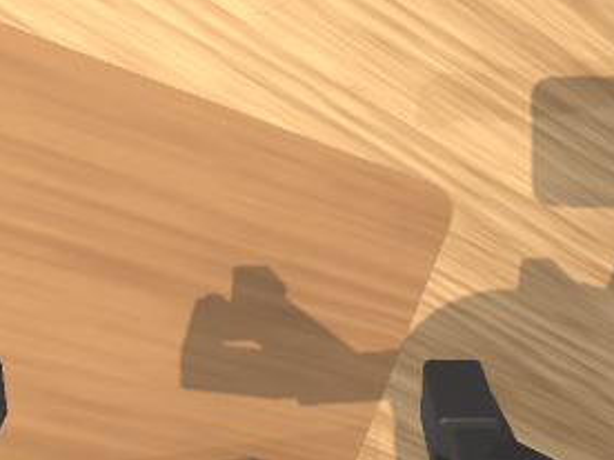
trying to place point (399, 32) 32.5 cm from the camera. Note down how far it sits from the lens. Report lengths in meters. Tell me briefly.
Looks like 0.28 m.
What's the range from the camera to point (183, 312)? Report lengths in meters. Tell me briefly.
Roughly 0.282 m from the viewpoint.
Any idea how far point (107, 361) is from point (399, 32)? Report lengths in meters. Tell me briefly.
They're about 0.146 m apart.
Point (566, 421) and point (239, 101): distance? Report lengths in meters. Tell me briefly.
0.185 m or so.
